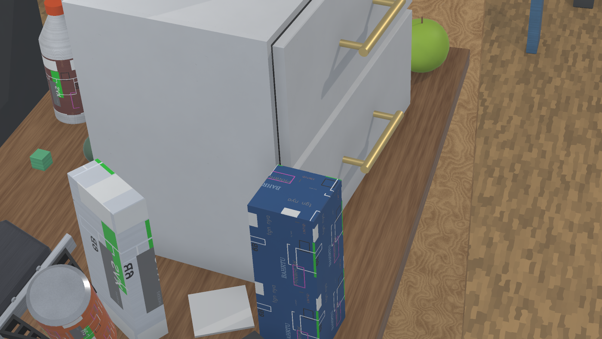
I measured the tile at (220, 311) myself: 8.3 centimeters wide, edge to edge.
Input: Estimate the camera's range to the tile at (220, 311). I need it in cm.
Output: Approximately 152.4 centimeters
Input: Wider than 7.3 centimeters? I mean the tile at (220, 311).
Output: Yes
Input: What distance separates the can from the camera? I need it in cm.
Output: Approximately 112.3 centimeters
